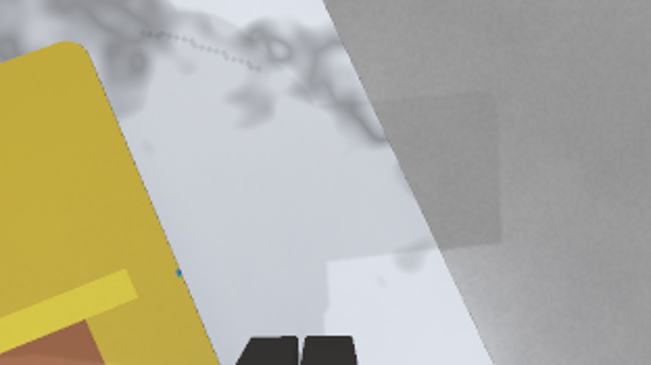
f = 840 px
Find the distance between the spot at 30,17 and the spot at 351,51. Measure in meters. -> ~0.047m.
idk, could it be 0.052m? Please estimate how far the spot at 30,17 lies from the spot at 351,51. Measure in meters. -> ~0.047m.
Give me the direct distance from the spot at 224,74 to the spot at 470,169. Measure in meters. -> ~0.041m.
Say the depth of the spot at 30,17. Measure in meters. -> ~0.123m.
